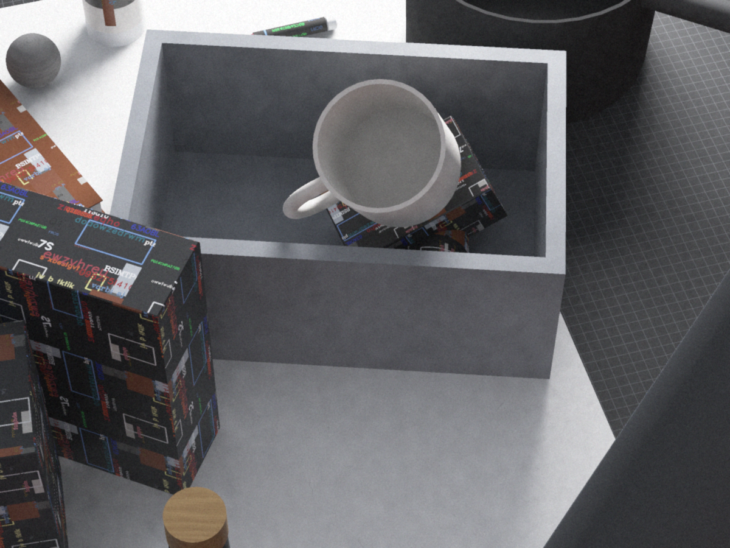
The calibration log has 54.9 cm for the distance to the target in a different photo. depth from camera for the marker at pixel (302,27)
About 145.9 cm.
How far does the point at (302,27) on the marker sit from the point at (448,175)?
About 31.6 cm.
